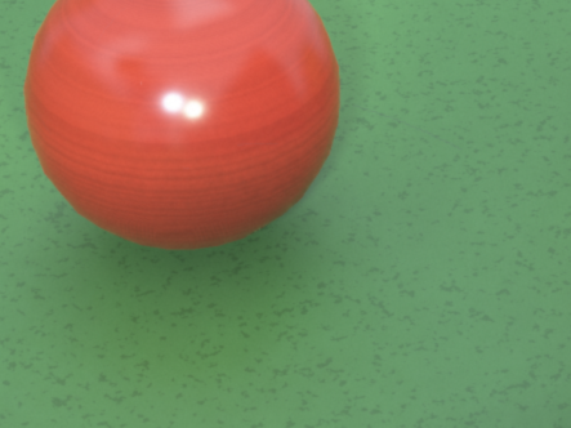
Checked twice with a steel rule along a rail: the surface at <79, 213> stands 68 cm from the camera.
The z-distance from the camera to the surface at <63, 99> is 65.6 cm.
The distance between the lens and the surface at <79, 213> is 68 cm.
